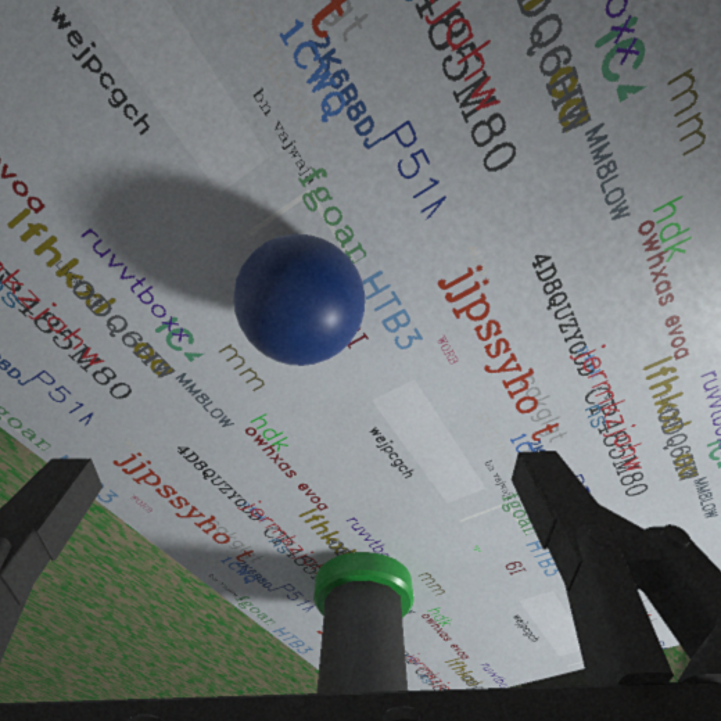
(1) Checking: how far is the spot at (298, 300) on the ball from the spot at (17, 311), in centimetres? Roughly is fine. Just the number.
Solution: 20
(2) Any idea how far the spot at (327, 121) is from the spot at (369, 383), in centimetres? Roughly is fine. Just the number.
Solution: 15
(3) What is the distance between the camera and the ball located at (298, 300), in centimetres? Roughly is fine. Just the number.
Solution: 19
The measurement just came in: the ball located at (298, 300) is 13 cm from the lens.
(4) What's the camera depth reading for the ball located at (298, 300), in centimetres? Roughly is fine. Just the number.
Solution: 13
